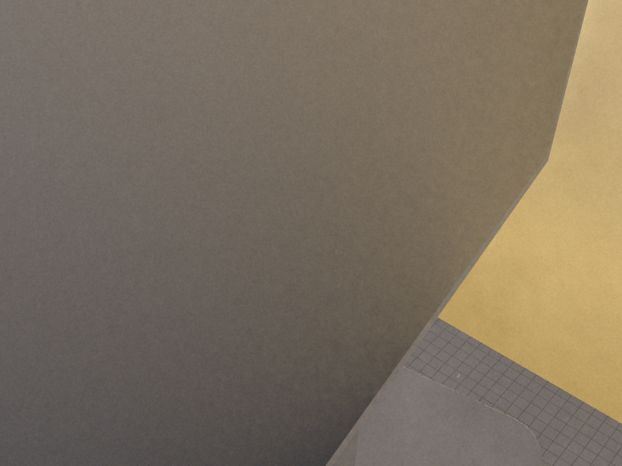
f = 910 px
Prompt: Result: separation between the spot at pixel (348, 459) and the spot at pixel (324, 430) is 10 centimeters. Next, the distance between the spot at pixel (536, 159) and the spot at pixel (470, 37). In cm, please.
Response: 22.9 centimeters

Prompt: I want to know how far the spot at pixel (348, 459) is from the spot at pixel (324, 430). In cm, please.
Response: 10 centimeters

